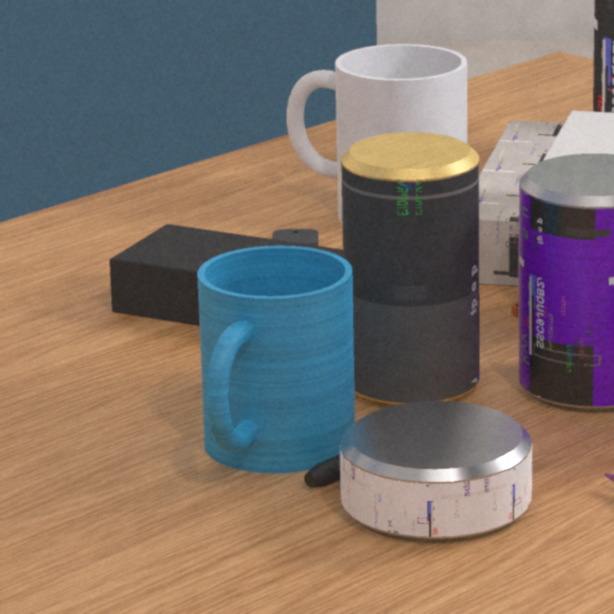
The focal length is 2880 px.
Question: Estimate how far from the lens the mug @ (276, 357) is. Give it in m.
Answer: 1.3 m

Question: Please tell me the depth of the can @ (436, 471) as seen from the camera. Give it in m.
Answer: 1.24 m

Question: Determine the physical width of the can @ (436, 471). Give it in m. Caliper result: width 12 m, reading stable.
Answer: 12 m can't be right. It looks like about 0.08 m.

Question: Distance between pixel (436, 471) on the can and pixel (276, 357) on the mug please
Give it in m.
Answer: 0.11 m

